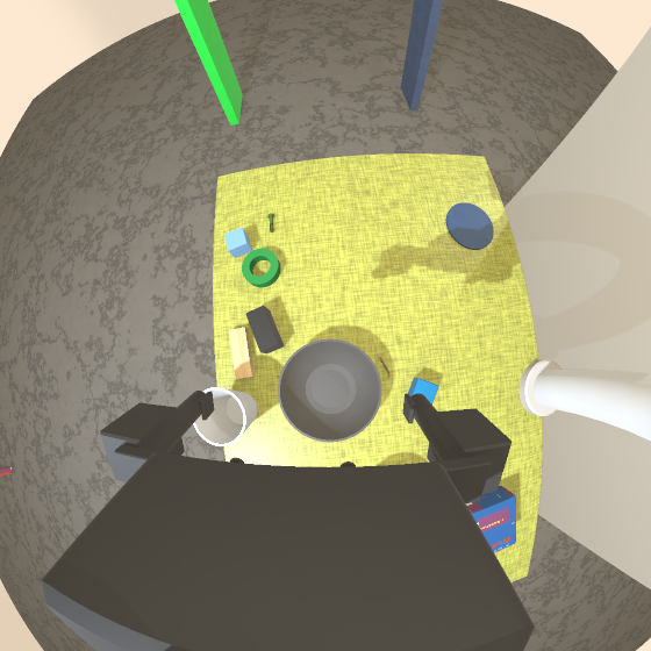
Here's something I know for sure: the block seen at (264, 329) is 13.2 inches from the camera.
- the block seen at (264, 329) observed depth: 13.2 inches
